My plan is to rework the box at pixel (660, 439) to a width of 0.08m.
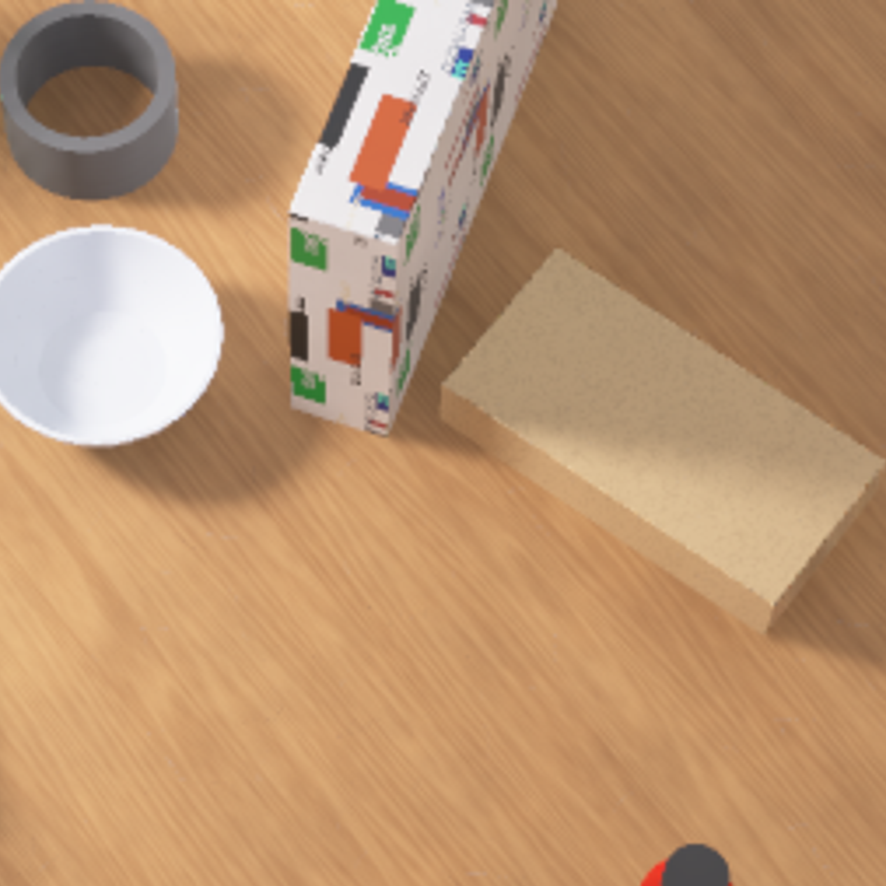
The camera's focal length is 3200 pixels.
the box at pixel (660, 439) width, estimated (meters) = 0.11
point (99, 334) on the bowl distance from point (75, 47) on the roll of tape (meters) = 0.17
